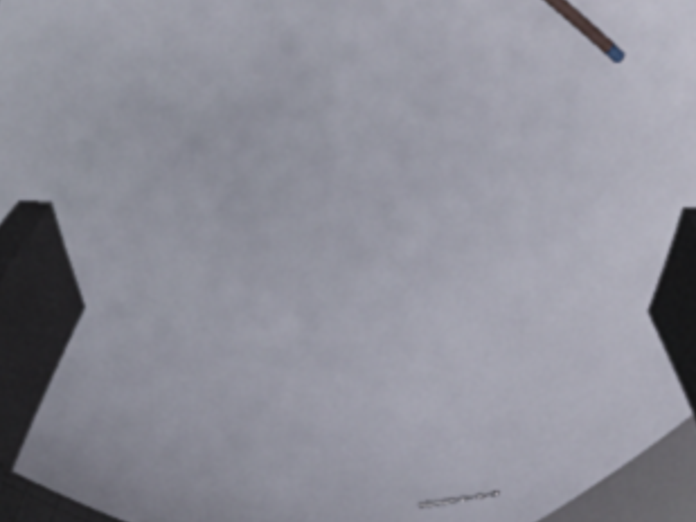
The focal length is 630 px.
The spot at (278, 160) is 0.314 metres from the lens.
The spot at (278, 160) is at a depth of 0.314 metres.
